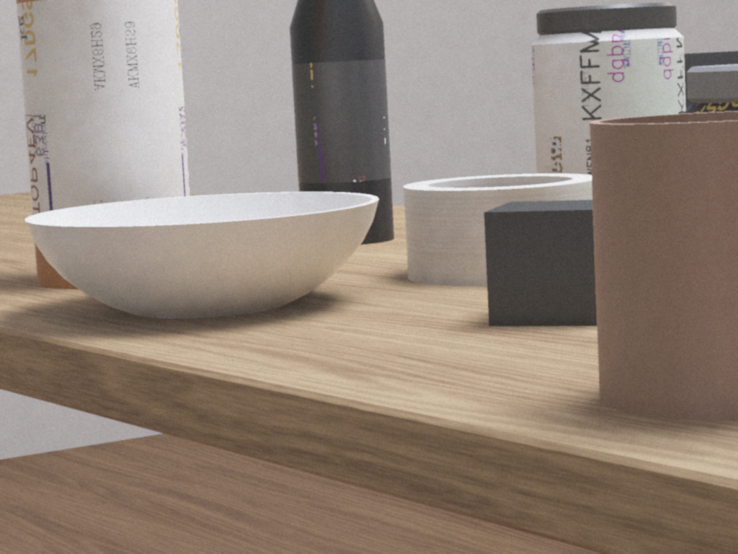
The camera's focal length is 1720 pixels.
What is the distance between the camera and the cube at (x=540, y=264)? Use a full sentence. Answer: Seen from the camera, the cube at (x=540, y=264) lies at a depth of 717 mm.
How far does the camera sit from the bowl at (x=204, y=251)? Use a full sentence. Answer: The distance from the camera to the bowl at (x=204, y=251) is 751 mm.
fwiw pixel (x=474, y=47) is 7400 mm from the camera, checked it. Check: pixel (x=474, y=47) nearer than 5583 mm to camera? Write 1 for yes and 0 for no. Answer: 0
